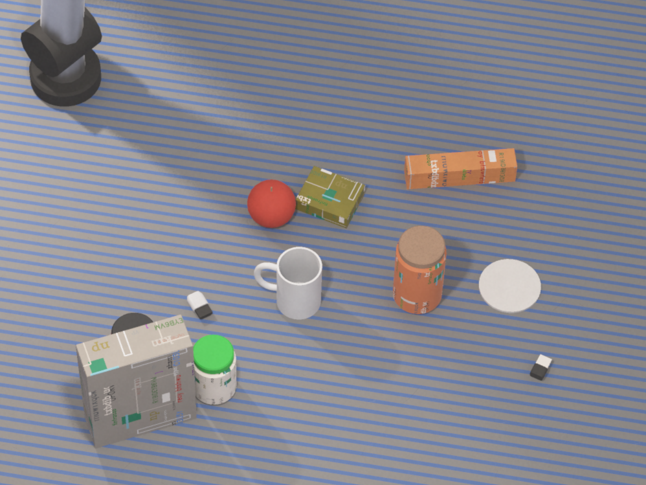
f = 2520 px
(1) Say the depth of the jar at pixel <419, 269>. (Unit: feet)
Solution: The camera sees the jar at pixel <419, 269> at a depth of 12.4 ft.
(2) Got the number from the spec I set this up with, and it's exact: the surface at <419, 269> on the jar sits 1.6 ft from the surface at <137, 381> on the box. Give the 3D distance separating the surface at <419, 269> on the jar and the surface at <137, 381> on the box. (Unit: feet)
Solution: As the crow flies, the surface at <419, 269> on the jar to the surface at <137, 381> on the box is 1.6 ft.
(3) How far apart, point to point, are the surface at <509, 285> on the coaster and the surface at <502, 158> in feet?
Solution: The direct distance between the surface at <509, 285> on the coaster and the surface at <502, 158> works out to 0.7 ft.
